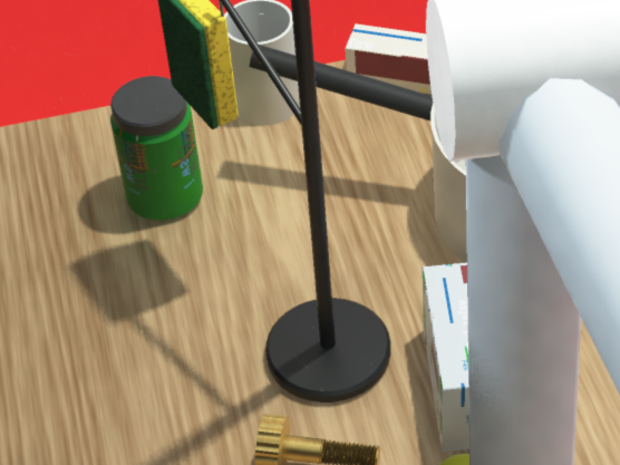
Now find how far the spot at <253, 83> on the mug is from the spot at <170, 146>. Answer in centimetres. The distance from the spot at <253, 83> on the mug to the spot at <170, 146> is 14.5 centimetres.
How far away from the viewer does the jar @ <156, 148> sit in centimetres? The camera sees the jar @ <156, 148> at a depth of 137.5 centimetres.
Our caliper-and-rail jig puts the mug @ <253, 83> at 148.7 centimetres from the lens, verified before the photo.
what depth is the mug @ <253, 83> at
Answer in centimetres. The camera sees the mug @ <253, 83> at a depth of 148.7 centimetres.
